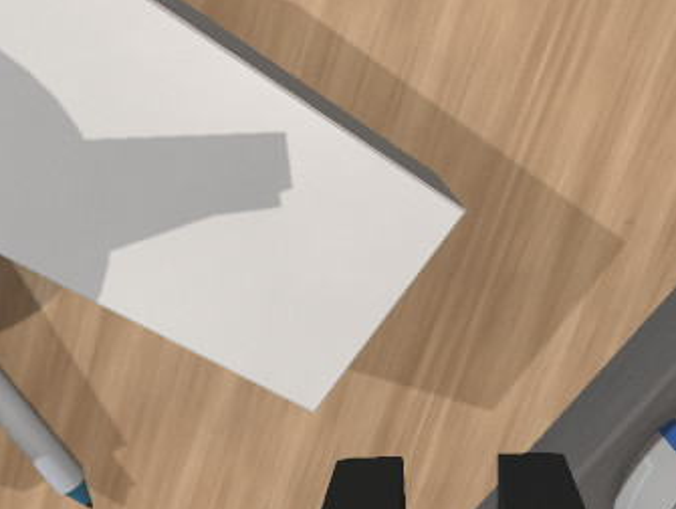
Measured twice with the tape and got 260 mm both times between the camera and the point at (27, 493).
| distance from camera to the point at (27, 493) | 260 mm |
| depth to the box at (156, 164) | 197 mm |
